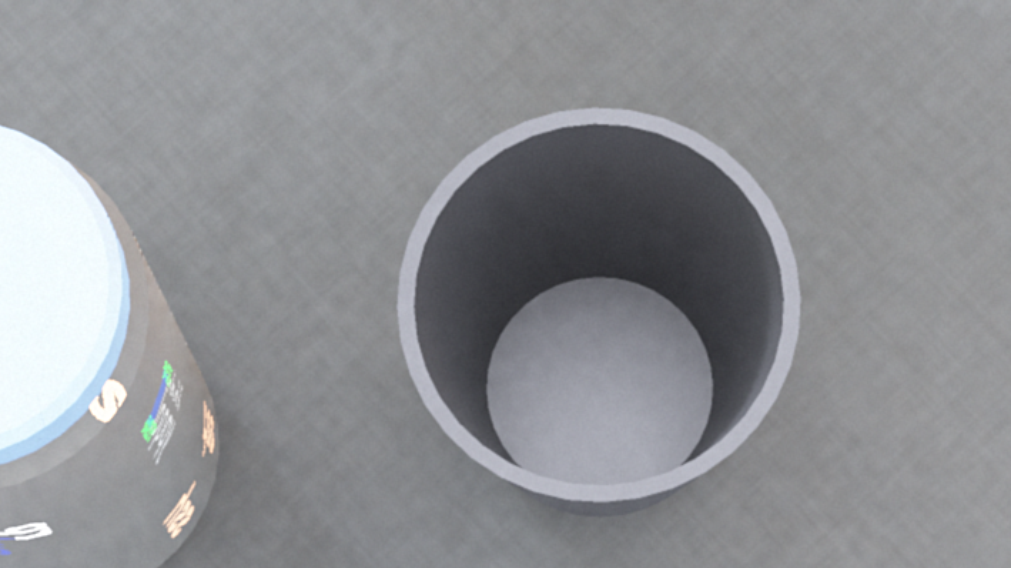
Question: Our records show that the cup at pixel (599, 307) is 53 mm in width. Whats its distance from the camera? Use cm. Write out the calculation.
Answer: True span = 5.3 cm (your figure)
Endpoints: (458, 444), (739, 164)
Span in the image = sqrt((739 - 458)**2 + (444 - 164)**2) = 397 px
Focal length ~ 4060 px
Depth = focal length * true span / span in the image = 4060 * 5.3 / 397 = 54.2 cm
